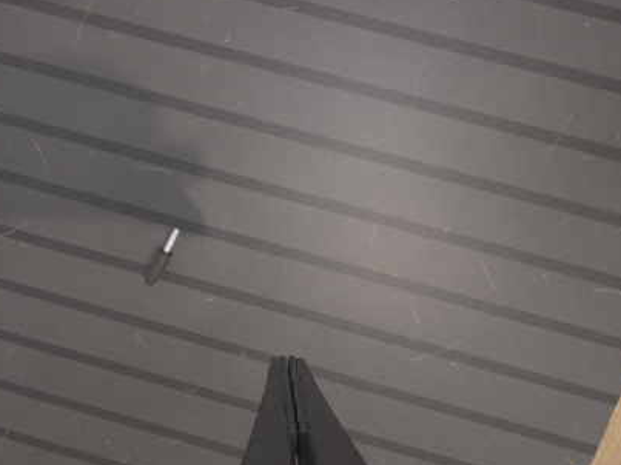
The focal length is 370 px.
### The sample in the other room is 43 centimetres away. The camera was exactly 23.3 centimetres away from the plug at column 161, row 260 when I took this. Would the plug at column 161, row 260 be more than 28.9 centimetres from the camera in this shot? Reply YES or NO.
NO

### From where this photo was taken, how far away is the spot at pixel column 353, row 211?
25 centimetres

